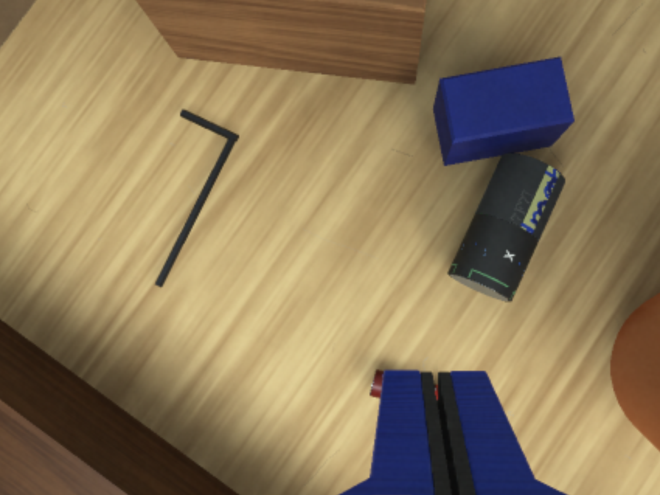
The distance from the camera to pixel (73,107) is 0.278 m.
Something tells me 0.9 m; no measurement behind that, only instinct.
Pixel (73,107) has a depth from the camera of 0.278 m.
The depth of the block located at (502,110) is 0.229 m.
